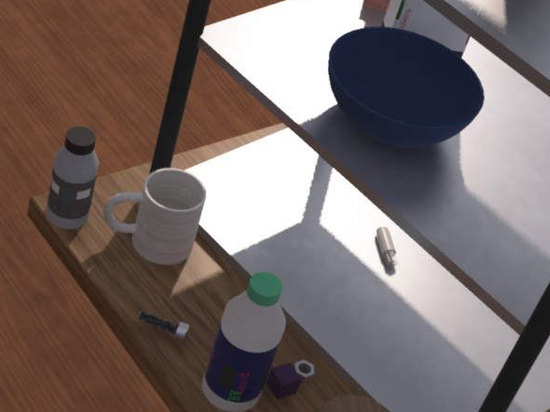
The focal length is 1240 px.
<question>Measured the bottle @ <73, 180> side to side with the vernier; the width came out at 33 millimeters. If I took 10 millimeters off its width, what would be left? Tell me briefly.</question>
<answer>That comes to 23 millimeters.</answer>
